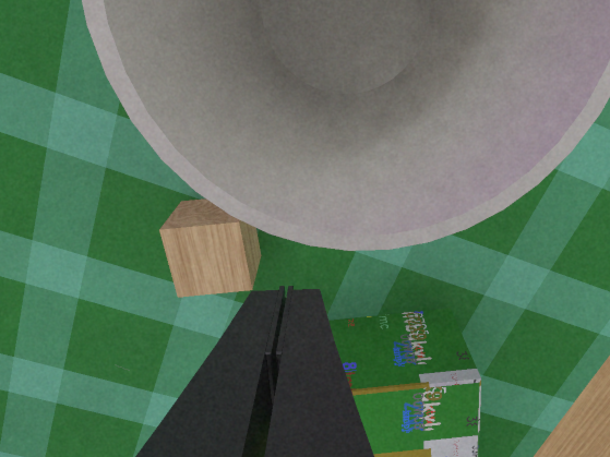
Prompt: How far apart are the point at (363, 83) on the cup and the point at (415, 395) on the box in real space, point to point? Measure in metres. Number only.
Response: 0.103

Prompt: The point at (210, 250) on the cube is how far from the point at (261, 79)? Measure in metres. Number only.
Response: 0.057

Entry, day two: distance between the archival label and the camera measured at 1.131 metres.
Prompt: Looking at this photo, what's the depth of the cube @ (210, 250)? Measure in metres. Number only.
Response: 0.153

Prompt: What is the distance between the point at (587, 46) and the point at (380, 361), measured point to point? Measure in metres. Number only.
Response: 0.121

